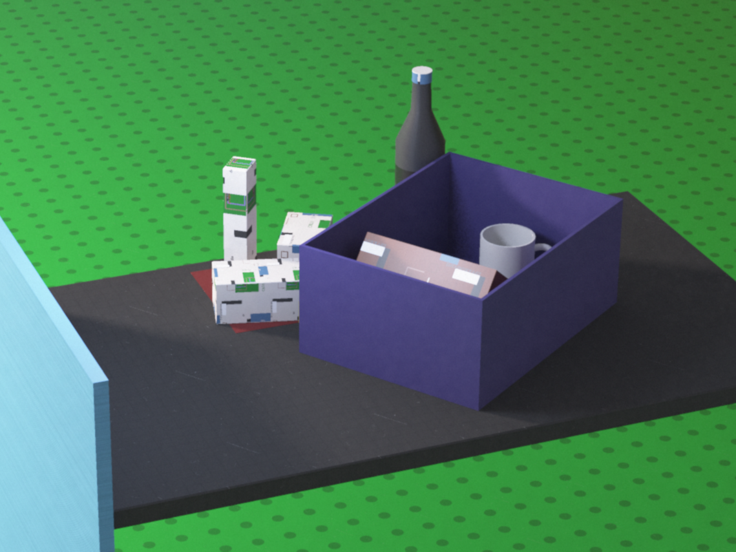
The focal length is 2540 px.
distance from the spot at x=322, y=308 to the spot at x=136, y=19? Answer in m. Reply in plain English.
Straight-line distance, the spot at x=322, y=308 to the spot at x=136, y=19: 3.21 m.
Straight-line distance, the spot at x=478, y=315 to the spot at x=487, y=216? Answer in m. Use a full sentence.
As the crow flies, the spot at x=478, y=315 to the spot at x=487, y=216 is 0.46 m.
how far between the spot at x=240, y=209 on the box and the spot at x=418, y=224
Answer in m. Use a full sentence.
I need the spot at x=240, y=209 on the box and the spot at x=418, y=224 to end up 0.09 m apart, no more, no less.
Taking depth into account, the spot at x=240, y=209 on the box and the spot at x=418, y=224 are 0.28 m apart.
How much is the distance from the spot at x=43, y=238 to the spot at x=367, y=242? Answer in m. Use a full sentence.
Between the spot at x=43, y=238 and the spot at x=367, y=242, the distance is 1.95 m.
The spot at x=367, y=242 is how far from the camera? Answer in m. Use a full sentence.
Measured from the camera, the spot at x=367, y=242 is 3.64 m away.
